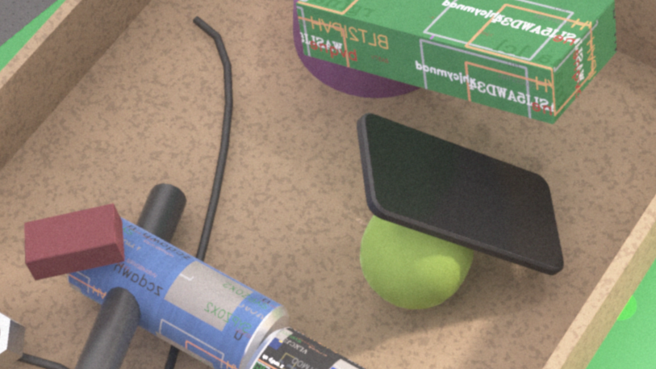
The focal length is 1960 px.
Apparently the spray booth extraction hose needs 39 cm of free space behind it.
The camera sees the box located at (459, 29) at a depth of 119.8 cm.
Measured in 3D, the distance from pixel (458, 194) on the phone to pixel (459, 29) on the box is 10.2 cm.
